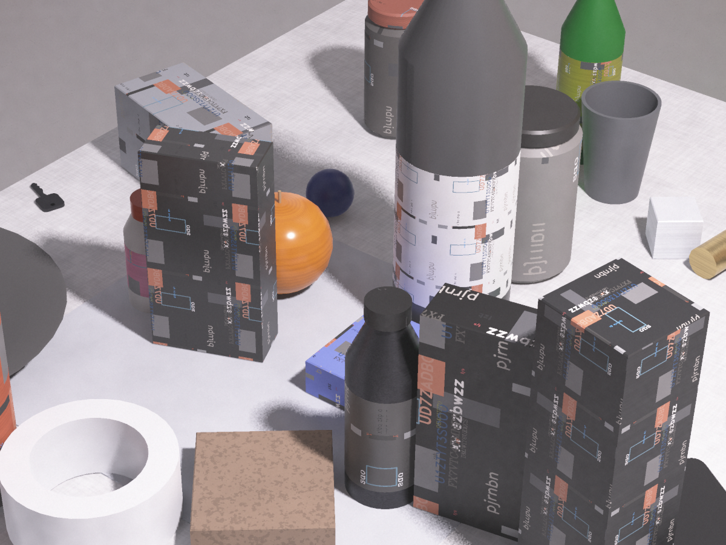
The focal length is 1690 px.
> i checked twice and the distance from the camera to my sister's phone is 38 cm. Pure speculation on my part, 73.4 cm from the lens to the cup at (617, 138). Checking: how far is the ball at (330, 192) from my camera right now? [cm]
137.2 cm.
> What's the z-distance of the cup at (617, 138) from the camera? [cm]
137.3 cm.
